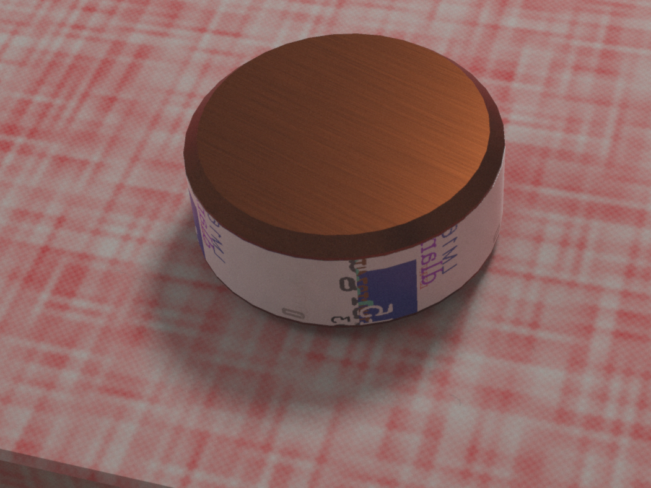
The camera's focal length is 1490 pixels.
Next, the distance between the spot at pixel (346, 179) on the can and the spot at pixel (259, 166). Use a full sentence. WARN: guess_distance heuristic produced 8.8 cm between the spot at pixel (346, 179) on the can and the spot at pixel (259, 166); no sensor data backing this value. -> In the real scene, the spot at pixel (346, 179) on the can and the spot at pixel (259, 166) are separated by 2.3 cm, point to point.
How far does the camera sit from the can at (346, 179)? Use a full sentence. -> The distance from the camera to the can at (346, 179) is 37.8 cm.
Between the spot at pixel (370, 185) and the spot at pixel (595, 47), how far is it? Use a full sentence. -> The segment joining the spot at pixel (595, 47) and the spot at pixel (370, 185) has a length of 11.9 cm.
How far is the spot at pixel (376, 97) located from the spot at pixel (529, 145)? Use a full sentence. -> Taking depth into account, the spot at pixel (376, 97) and the spot at pixel (529, 145) are 5.8 cm apart.
